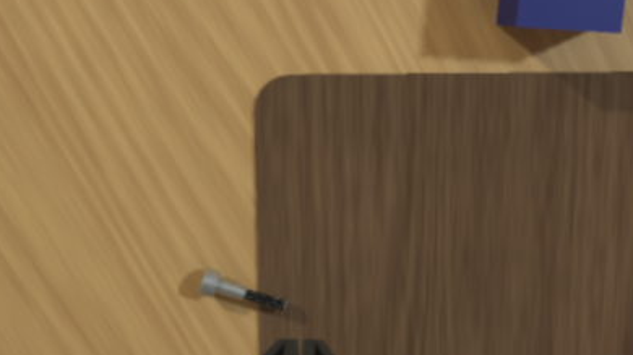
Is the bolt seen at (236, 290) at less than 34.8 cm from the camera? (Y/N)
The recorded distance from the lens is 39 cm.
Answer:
N
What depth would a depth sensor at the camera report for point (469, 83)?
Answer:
38.1 cm
